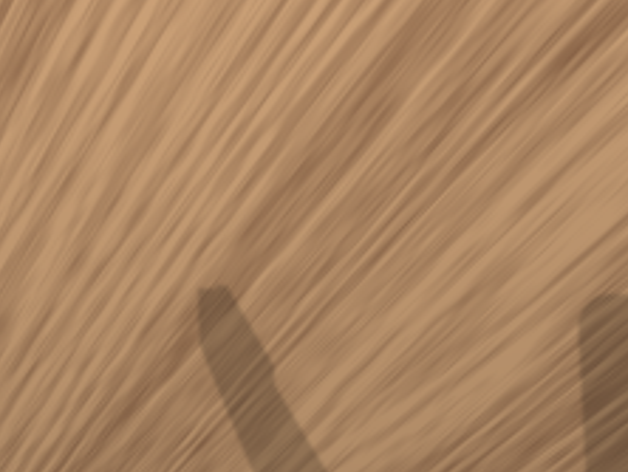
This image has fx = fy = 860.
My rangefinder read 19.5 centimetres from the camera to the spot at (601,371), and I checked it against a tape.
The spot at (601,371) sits 19.5 centimetres from the camera.
